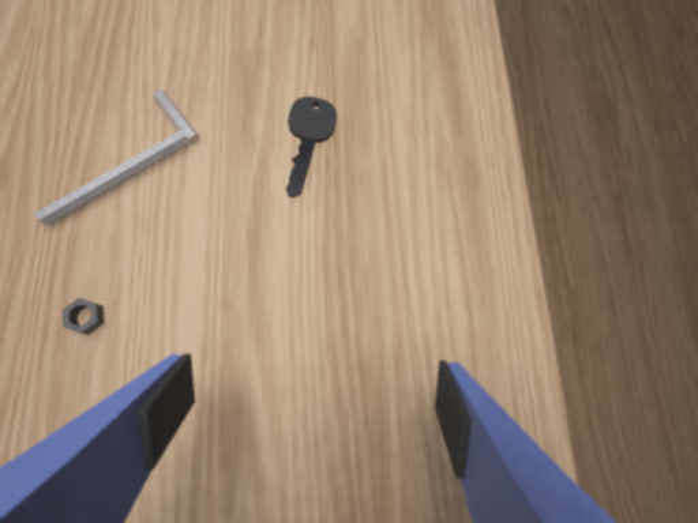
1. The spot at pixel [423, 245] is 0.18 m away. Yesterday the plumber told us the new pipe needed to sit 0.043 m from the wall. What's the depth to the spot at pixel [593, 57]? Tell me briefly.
1.019 m from the camera.
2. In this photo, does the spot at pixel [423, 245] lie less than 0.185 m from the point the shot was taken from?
Yes
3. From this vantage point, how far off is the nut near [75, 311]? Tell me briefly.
0.156 m from the camera.
